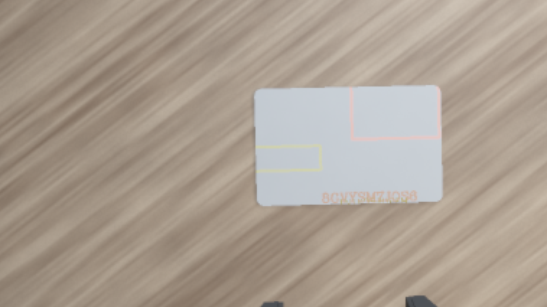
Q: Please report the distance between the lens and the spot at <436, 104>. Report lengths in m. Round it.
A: 0.25 meters
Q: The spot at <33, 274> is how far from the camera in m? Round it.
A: 0.26 meters
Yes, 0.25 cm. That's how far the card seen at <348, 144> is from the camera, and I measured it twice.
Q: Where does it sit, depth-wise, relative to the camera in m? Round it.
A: That 0.25 cm doesn't fit this picture. I'd estimate 0.25 meters.
